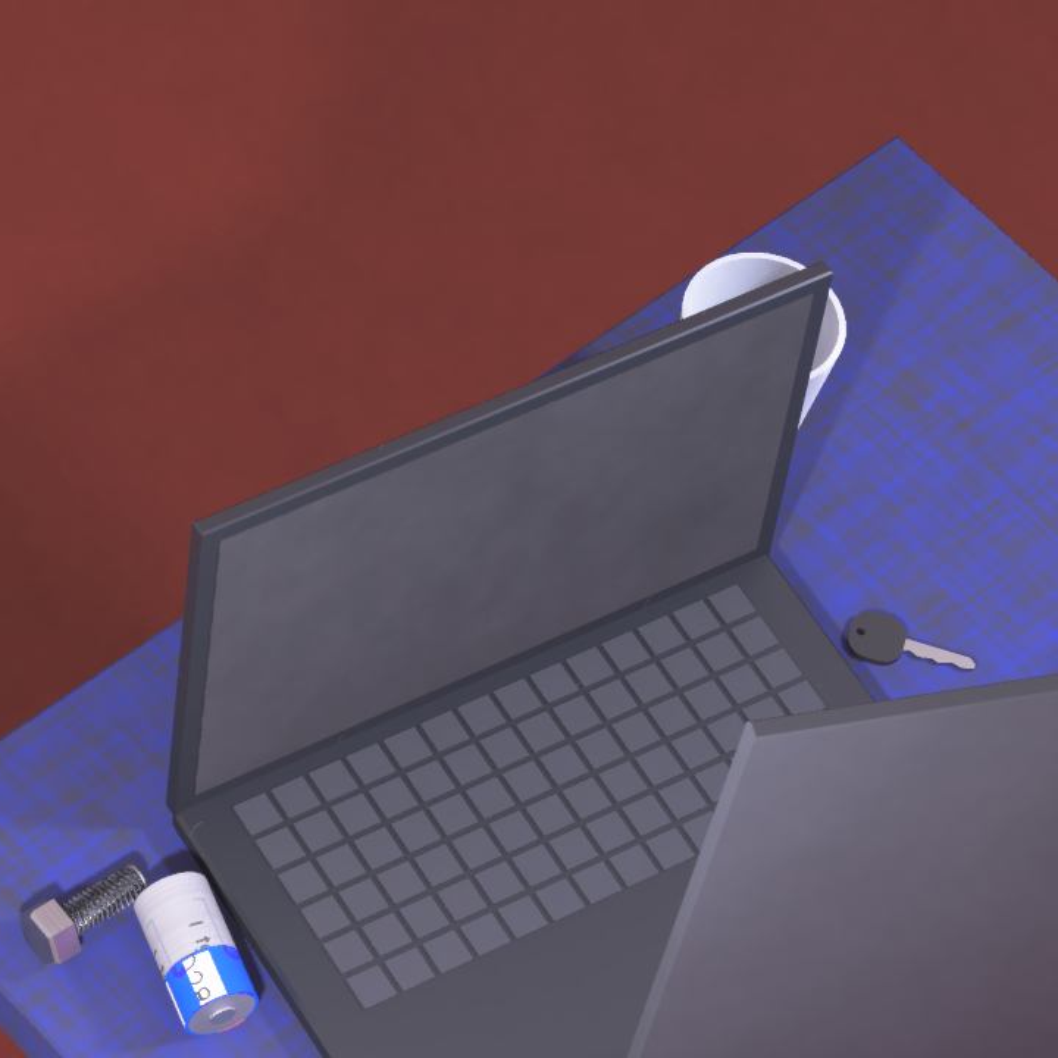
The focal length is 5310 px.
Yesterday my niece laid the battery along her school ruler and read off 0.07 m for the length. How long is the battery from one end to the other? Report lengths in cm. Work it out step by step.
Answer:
Actual span: about 7.0 cm (as stated)
There's nothing to calculate: the length is 7.0 cm.
